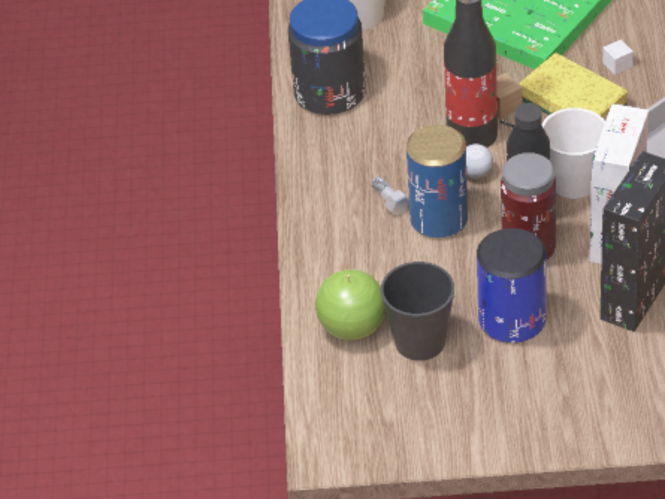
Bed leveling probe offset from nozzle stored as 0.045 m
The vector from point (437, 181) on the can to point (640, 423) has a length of 0.36 m.
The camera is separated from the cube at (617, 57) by 2.89 m.
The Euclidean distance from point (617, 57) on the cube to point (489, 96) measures 0.2 m.
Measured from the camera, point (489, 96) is 2.78 m away.
